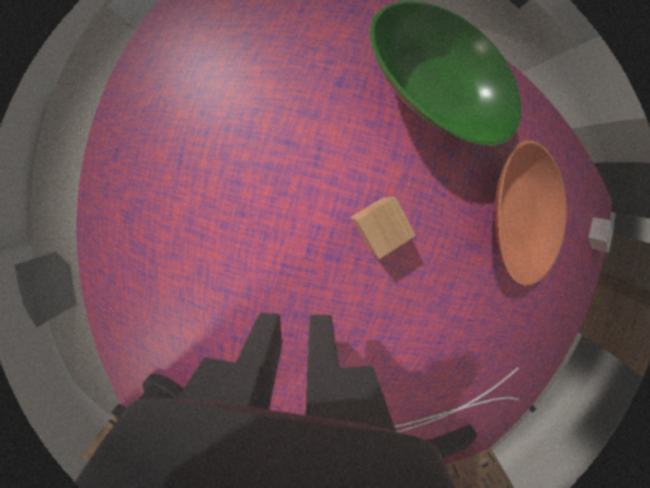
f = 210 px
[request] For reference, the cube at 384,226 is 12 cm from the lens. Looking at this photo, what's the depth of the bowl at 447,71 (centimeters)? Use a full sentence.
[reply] The bowl at 447,71 sits 11.9 centimetres from the camera.
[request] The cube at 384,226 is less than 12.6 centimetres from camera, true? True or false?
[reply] true
